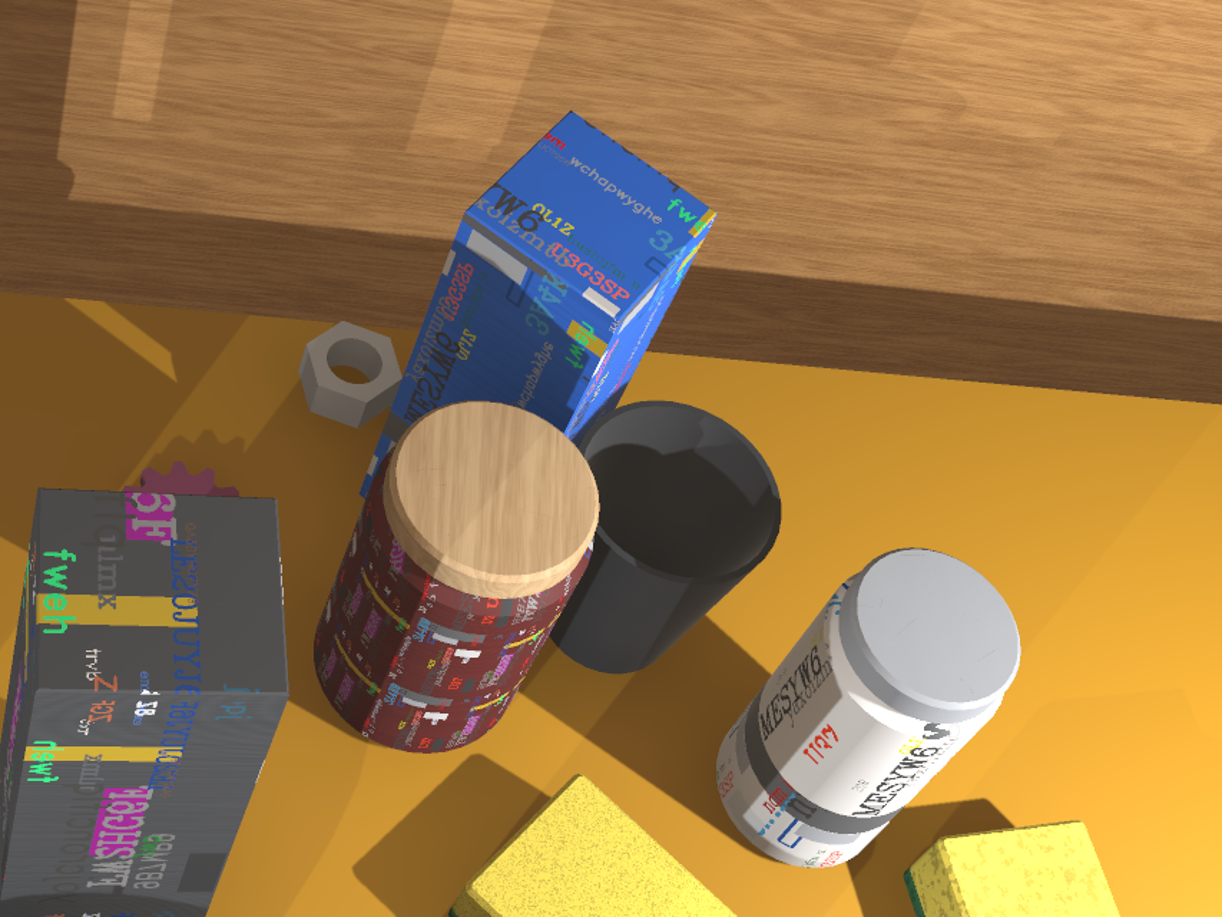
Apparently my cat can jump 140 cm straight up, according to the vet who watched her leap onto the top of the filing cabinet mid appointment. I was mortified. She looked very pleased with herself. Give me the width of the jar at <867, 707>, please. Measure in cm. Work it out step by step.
Depth ≈ 78.9 cm
Edges: (798, 641), (934, 774)
Apparent size = sqrt((934 - 798)^2 + (774 - 641)^2) = 190 px
Focal length ≈ 2080 px
Actual size = depth * apparent size / focal length = 78.9 * 190 / 2080 = 7.2 cm
